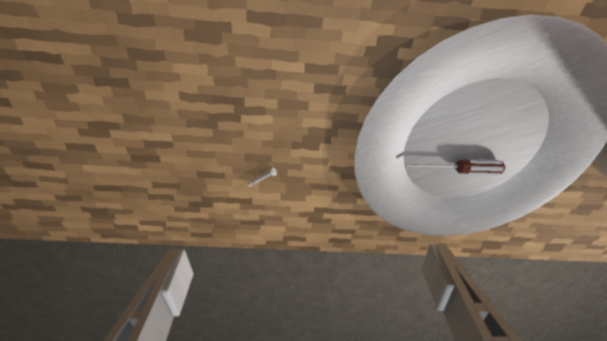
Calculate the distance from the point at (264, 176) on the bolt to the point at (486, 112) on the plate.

roughly 20.8 cm

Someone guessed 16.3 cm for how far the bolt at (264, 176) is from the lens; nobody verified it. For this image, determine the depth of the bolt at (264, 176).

roughly 29.9 cm

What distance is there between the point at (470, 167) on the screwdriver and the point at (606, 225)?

roughly 22.7 cm

